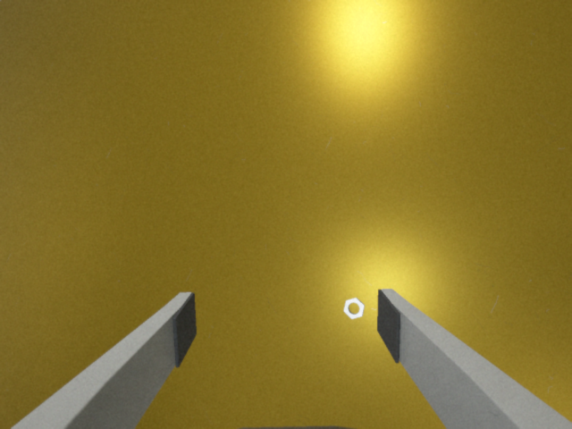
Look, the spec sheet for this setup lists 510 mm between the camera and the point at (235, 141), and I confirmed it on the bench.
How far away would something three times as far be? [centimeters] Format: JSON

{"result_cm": 153}

